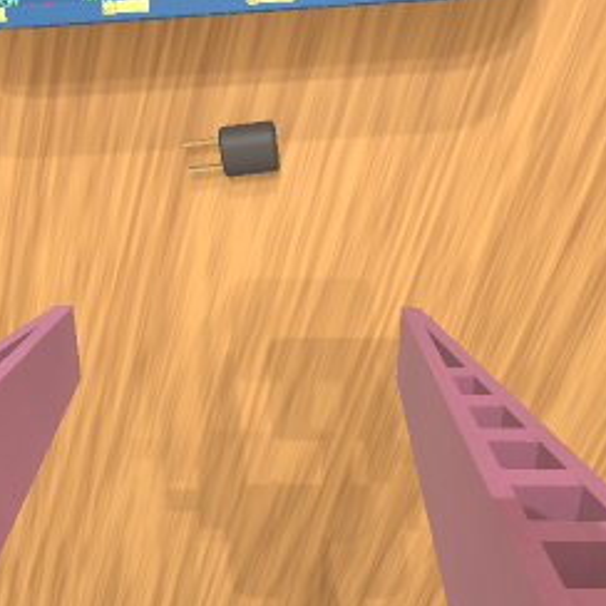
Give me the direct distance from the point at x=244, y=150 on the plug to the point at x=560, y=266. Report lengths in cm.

17.7

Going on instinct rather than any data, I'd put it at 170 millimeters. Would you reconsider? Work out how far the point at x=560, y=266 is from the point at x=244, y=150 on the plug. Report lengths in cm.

17.7

